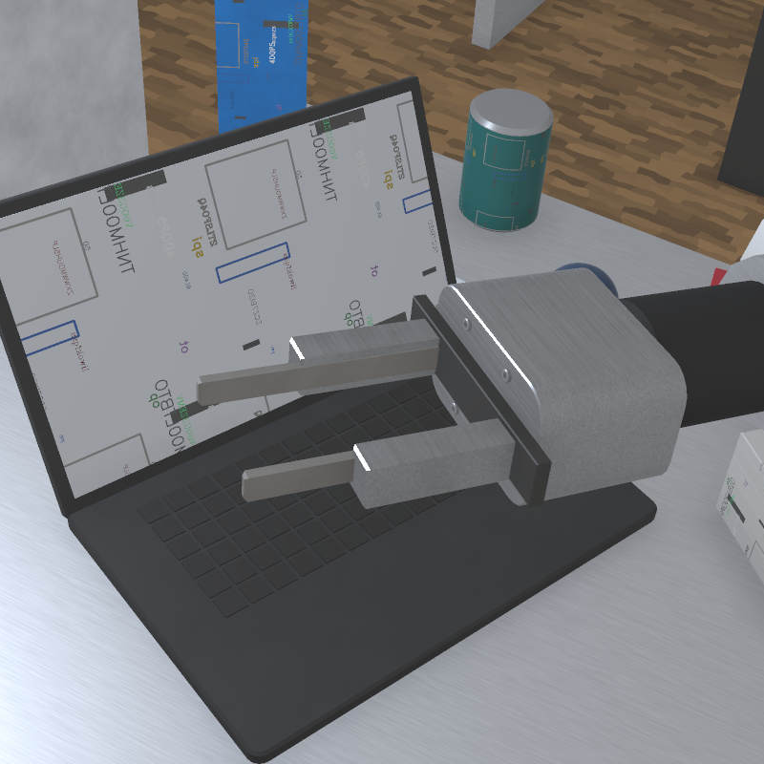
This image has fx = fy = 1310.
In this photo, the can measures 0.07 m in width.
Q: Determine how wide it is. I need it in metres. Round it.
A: 0.07 m
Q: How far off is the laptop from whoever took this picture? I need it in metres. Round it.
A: approximately 0.9 m
